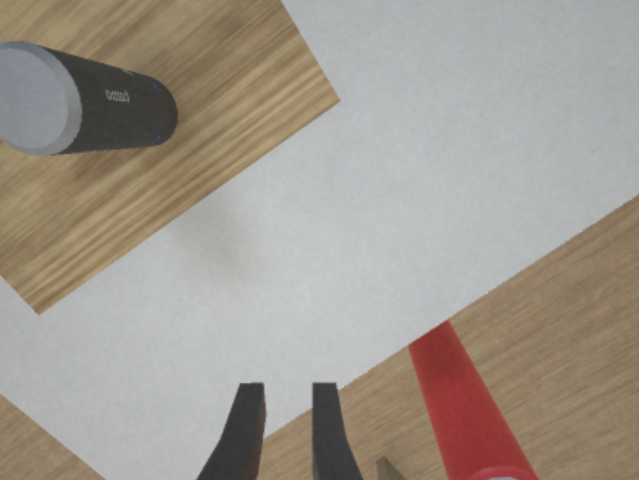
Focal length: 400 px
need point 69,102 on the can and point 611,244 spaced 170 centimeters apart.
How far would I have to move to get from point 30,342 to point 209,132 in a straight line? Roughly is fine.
about 28 centimeters

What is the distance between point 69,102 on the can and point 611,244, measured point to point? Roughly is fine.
about 146 centimeters

